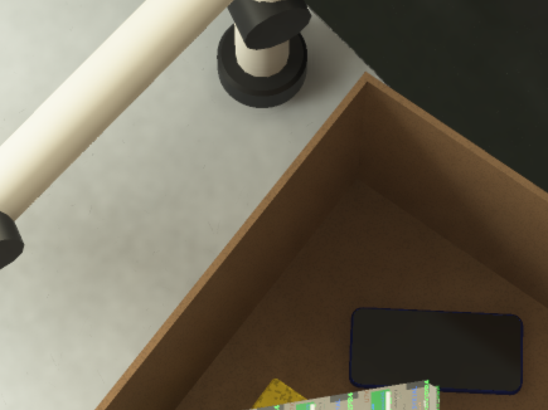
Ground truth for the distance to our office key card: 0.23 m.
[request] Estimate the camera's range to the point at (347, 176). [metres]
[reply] 2
